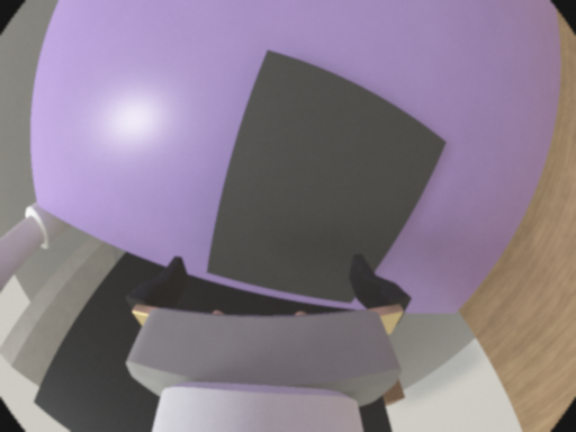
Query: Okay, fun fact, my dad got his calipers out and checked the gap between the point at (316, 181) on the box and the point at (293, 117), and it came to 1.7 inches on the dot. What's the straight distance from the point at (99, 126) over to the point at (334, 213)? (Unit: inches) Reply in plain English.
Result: Straight line: 8.3 inches.
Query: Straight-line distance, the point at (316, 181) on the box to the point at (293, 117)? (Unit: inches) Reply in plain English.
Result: I get 1.7 inches.
